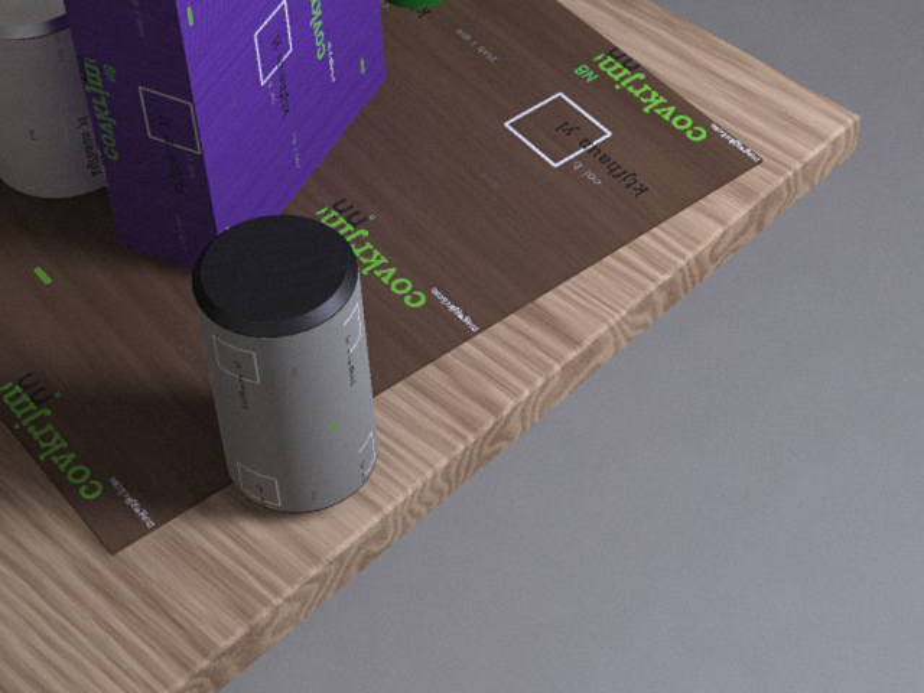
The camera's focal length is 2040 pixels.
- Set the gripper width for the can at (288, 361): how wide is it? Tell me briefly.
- The width of the can at (288, 361) is 6.3 centimetres.
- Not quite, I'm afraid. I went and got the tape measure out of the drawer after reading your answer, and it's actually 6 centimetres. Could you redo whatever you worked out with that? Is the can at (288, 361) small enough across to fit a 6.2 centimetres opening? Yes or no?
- yes
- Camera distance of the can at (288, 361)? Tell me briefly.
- The distance from the camera to the can at (288, 361) is 75.4 centimetres.
